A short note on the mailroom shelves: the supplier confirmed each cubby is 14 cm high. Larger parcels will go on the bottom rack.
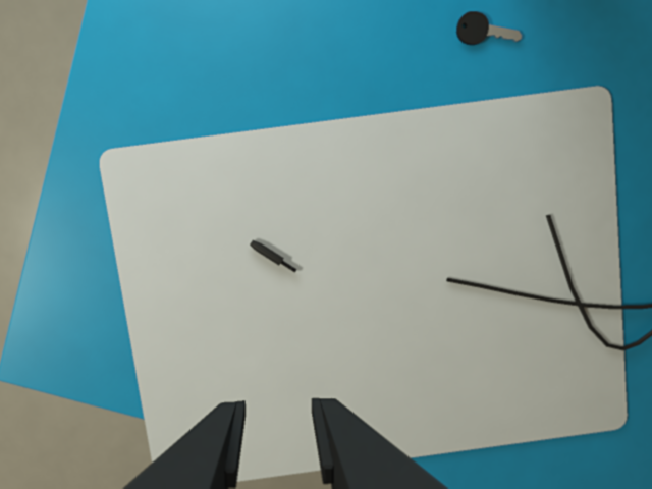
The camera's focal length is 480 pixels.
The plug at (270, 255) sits 37.5 cm from the camera.
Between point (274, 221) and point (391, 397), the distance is 17.8 cm.
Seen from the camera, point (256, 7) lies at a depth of 36.3 cm.
